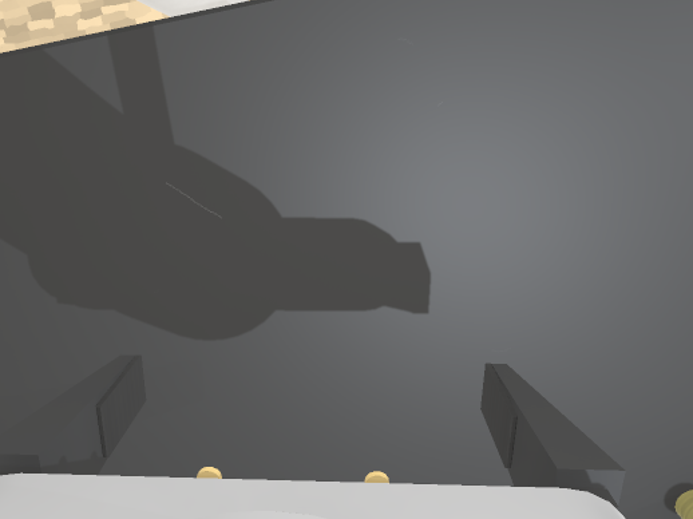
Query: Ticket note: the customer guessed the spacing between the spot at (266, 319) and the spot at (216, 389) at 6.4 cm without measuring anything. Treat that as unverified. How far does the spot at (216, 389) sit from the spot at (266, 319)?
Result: 4.1 cm
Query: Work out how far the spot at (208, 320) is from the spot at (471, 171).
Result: 12.2 cm
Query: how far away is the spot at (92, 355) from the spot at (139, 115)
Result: 10.3 cm
